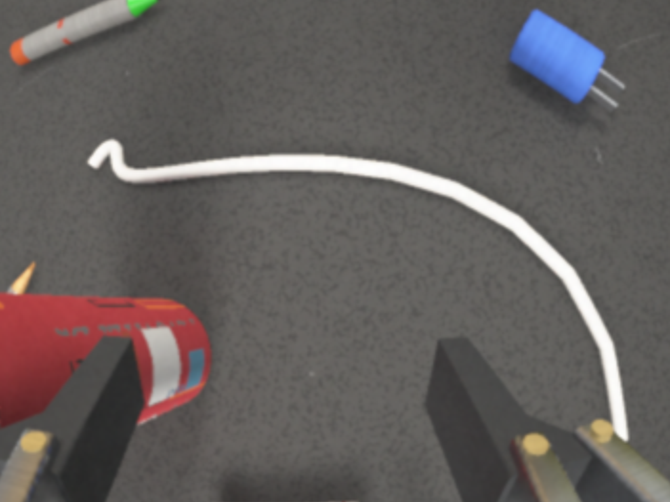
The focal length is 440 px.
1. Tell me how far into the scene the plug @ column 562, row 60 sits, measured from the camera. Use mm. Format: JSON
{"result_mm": 168}
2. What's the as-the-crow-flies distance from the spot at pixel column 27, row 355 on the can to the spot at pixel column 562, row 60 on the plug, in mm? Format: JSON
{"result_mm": 226}
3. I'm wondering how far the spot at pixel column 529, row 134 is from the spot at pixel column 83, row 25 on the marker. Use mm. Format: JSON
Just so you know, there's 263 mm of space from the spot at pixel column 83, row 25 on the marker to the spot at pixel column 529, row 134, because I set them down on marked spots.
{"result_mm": 263}
